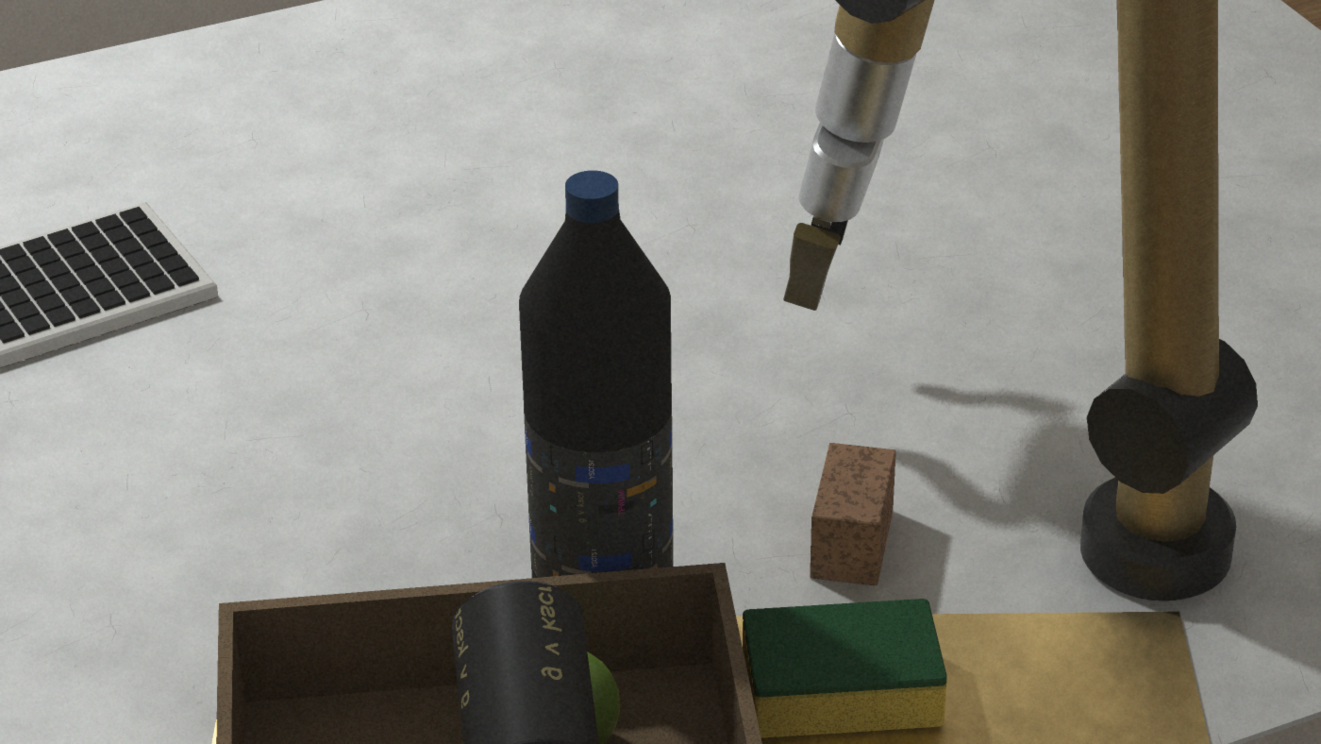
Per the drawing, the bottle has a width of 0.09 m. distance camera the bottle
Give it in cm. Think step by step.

True span ≈ 9.0 cm (as stated)
Opposite edges: (523, 375), (671, 369)
Span in pixels = √((671 − 523)² + (375 − 369)²) = 148 px
Focal length ≈ 2840 px
Distance = focal length × true span / span in pixels = 2840 × 9.0 / 148 = 172.7 cm
